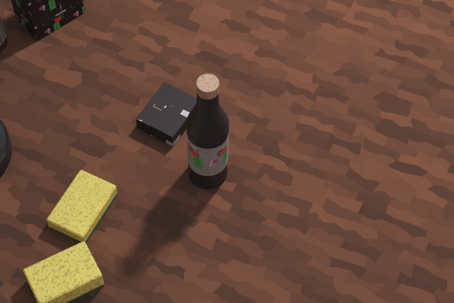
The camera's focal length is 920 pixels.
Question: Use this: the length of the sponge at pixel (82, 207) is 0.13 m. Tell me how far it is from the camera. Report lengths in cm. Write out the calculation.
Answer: Actual span: about 13.0 cm, as given
Endpoints: (64, 234), (100, 178)
Span in pixels = sqrt((100 - 64)^2 + (234 - 178)^2) = 67 px
Depth = focal length * actual span / span in pixels = 920 * 13.0 / 67 = 178.5 cm
